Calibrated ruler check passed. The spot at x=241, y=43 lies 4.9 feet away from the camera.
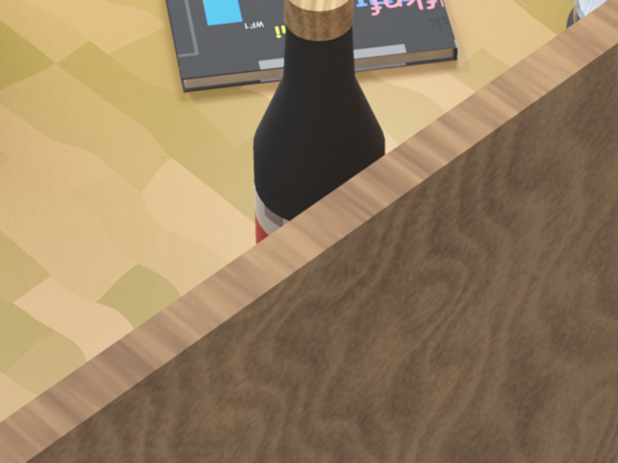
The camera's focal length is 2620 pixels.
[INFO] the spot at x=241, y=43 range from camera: 4.9 feet.
